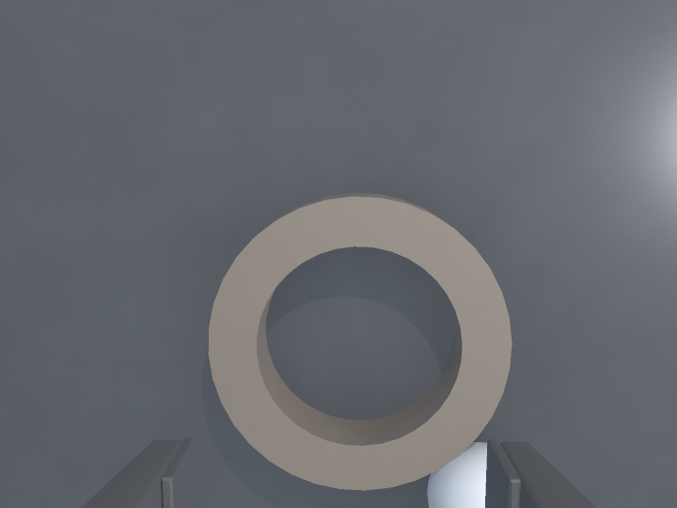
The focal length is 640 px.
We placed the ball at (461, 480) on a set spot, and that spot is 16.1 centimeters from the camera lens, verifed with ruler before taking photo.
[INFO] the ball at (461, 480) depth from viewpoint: 16.1 centimeters
